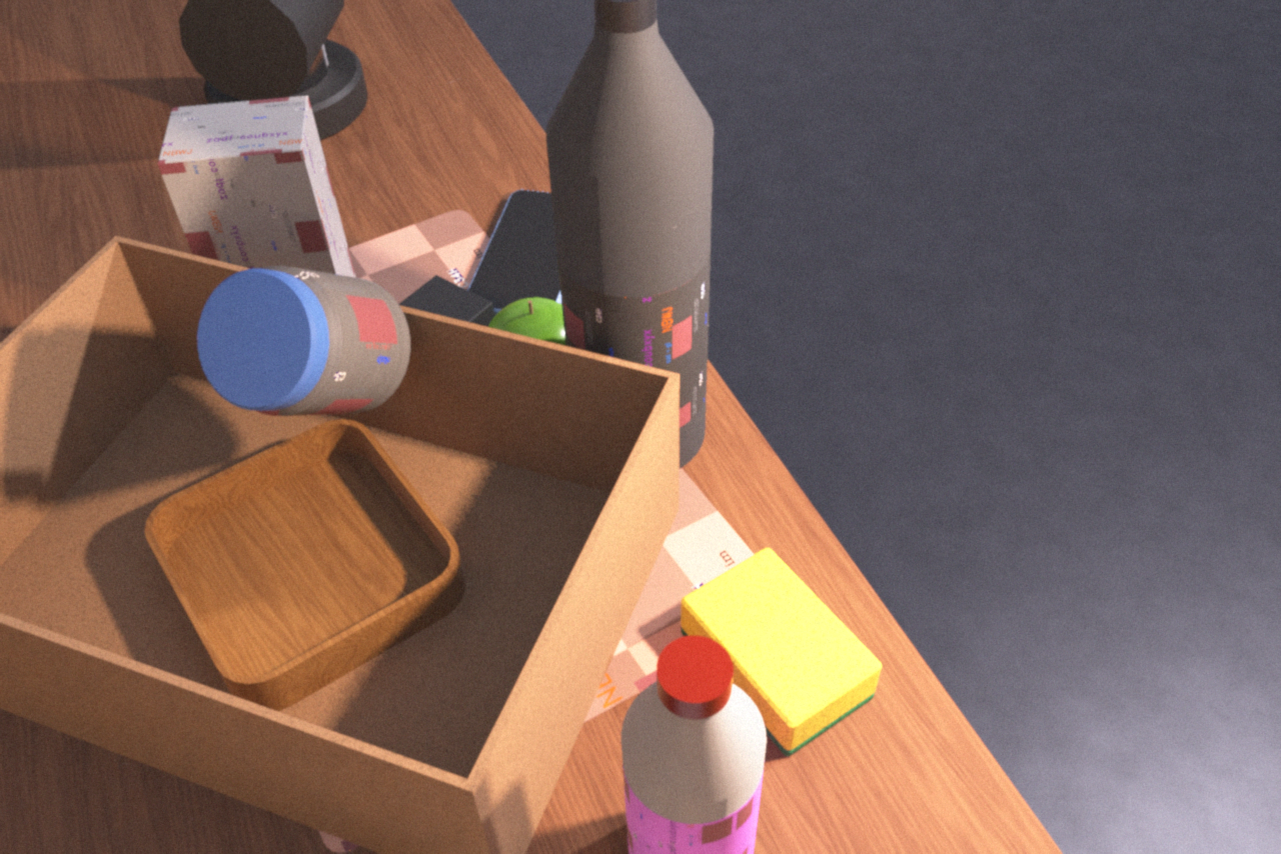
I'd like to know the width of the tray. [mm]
149 mm
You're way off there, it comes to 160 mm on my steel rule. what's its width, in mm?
160 mm
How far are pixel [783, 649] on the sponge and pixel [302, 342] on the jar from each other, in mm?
320 mm
